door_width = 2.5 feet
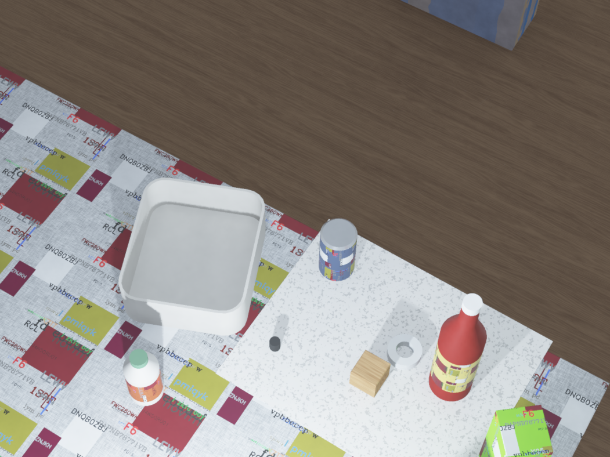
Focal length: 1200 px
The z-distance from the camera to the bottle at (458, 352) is 6.3 feet.
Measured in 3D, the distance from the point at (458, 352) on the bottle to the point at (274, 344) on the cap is 1.2 feet.
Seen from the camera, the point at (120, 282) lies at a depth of 6.9 feet.
